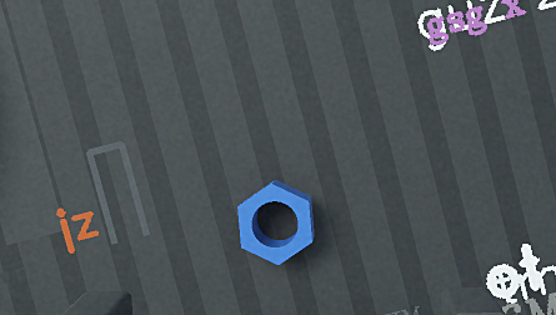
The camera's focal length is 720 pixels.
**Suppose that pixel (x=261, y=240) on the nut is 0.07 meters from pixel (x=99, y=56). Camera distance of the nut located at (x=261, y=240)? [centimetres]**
20.2

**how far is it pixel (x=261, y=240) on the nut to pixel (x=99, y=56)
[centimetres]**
7

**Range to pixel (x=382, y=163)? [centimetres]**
20.4

